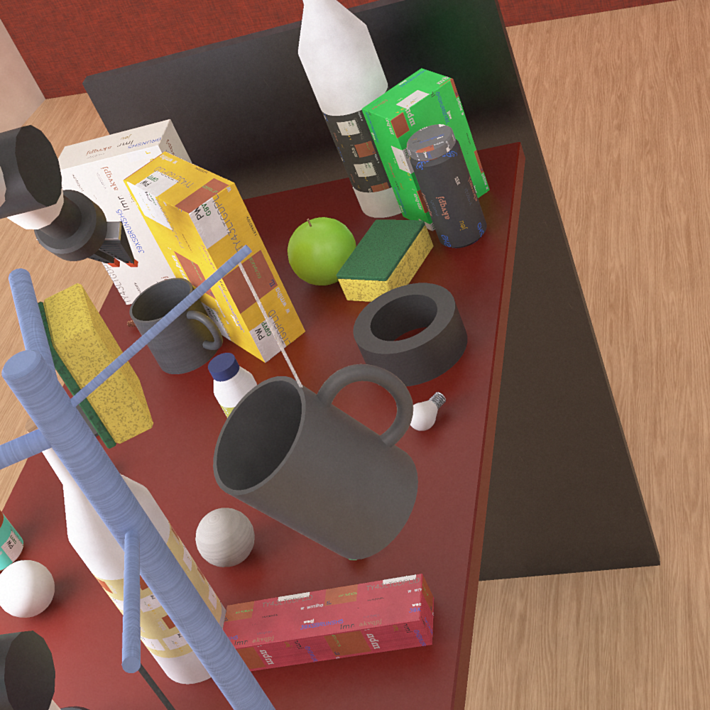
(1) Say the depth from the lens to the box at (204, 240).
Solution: 1.329 m
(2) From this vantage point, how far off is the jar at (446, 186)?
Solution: 1.415 m
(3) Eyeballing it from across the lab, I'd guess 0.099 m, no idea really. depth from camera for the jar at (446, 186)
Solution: 1.415 m
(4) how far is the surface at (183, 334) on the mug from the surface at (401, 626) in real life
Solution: 0.537 m
